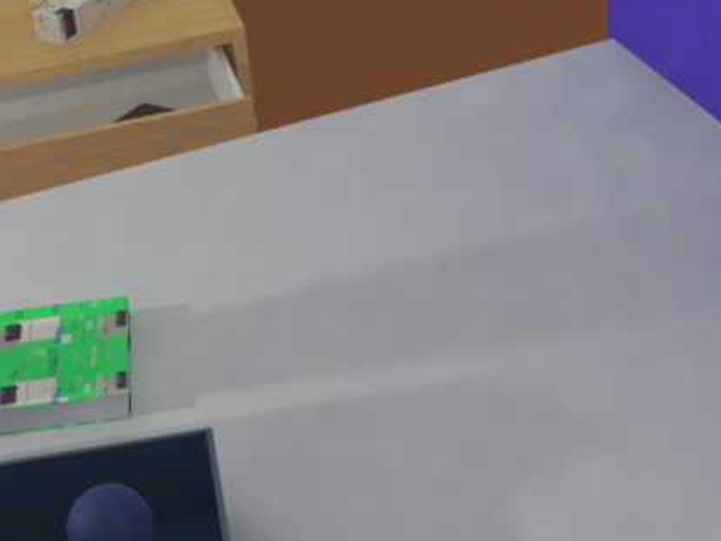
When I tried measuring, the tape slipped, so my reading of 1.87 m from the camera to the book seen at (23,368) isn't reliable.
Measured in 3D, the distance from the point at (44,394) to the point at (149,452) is 0.18 m.
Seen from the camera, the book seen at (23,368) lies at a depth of 1.62 m.
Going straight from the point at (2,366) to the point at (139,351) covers 0.11 m.
